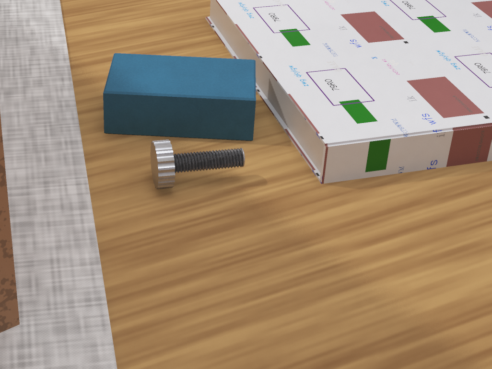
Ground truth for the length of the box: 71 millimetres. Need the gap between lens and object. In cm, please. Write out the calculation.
Real size = 7.1 cm (as stated)
Endpoints: (103, 92), (255, 100)
Size in pixels = sqrt((255 - 103)^2 + (100 - 92)^2) = 152 px
Focal length: about 950 px
Depth = focal length * real size / size in pixels = 950 * 7.1 / 152 = 44.4 cm
